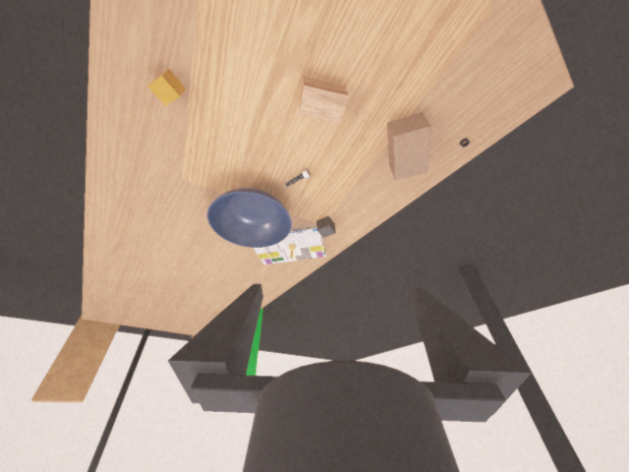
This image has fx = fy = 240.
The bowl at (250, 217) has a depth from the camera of 518 millimetres.
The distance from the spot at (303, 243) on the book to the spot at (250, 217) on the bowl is 145 millimetres.
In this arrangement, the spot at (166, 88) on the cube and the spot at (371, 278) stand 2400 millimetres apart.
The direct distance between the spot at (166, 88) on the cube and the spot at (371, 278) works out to 2400 millimetres.
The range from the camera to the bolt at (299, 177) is 426 millimetres.
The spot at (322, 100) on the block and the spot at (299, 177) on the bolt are 143 millimetres apart.
